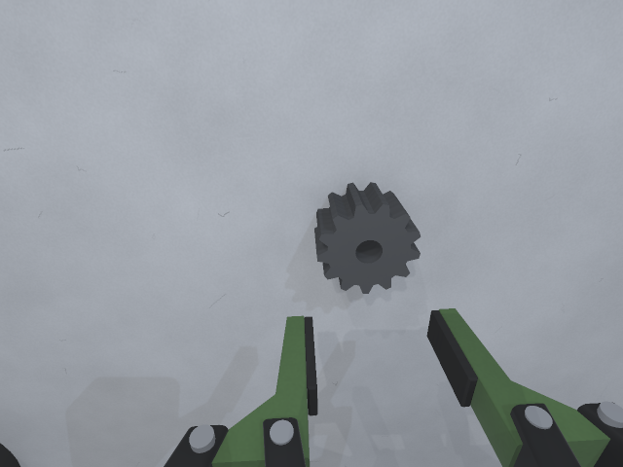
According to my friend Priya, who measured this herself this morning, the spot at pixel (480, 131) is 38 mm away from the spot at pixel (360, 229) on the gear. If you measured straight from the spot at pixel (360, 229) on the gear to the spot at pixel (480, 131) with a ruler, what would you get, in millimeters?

38 mm

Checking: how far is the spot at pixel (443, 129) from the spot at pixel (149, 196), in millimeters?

approximately 74 mm

